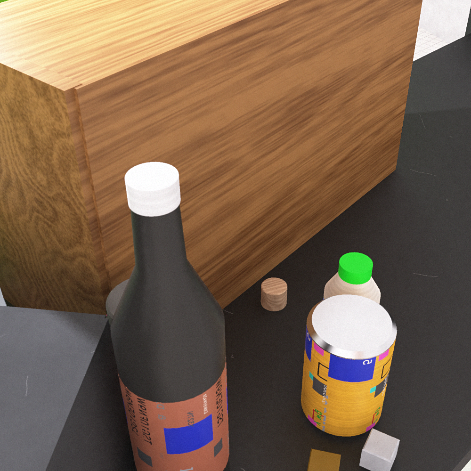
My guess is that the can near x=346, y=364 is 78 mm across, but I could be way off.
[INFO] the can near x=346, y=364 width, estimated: 71 mm
